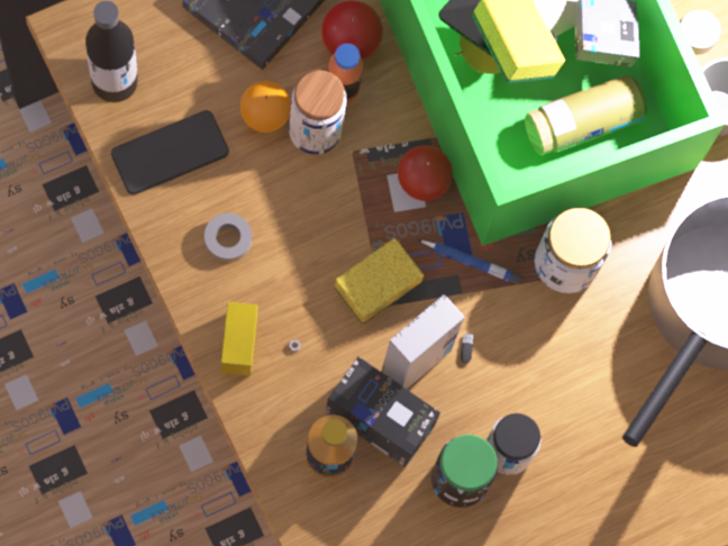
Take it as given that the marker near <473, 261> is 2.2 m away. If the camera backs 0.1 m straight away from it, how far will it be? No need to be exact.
2.3 m
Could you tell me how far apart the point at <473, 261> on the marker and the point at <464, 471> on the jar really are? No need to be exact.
Approximately 0.2 m
